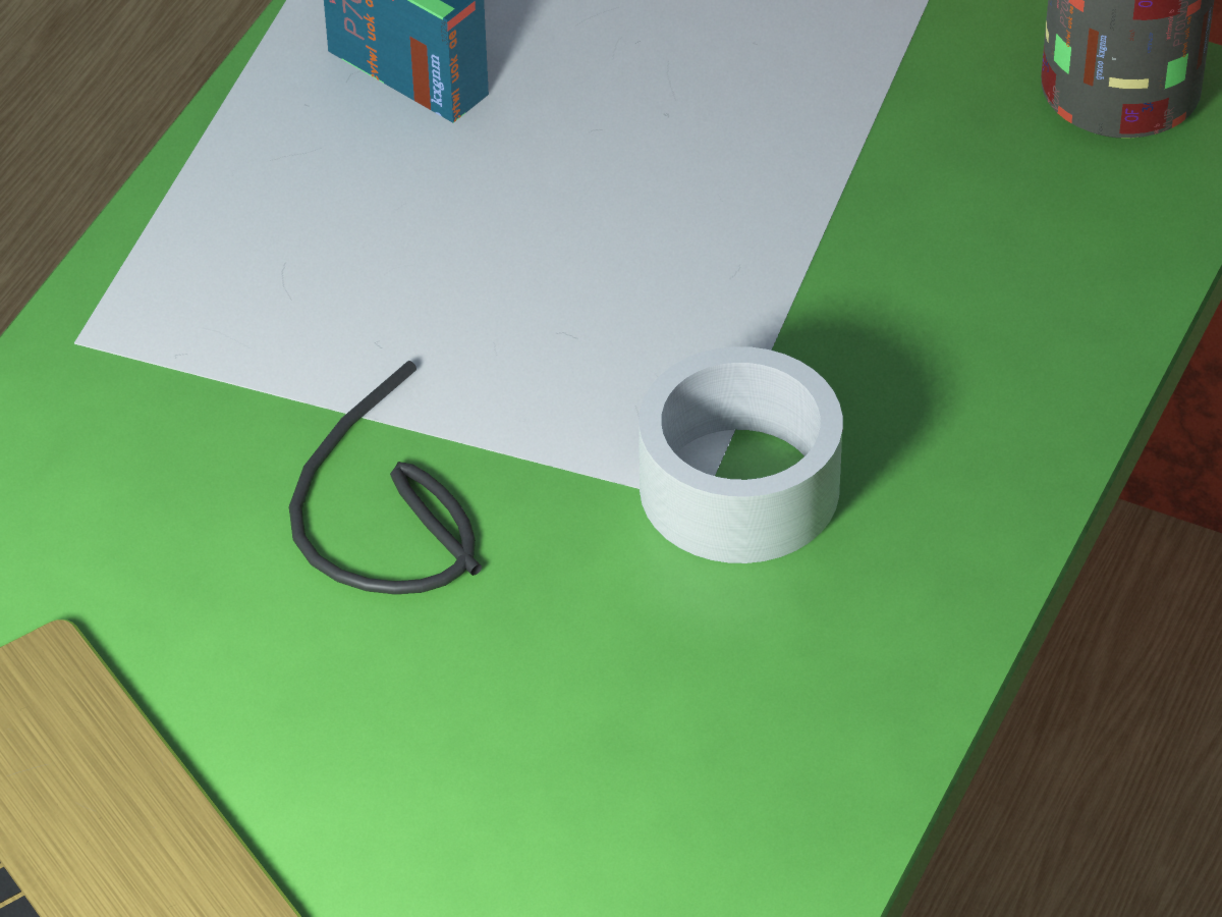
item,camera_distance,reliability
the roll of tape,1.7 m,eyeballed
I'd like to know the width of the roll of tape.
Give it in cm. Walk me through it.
Distance ~ 180.1 cm
Edge pixels: (640, 454), (840, 454)
Size in pixels = 840 - 640 = 200 px
Focal length ~ 3800 px
Real size = distance * size in pixels / focal length = 180.1 * 200 / 3800 = 9.5 cm
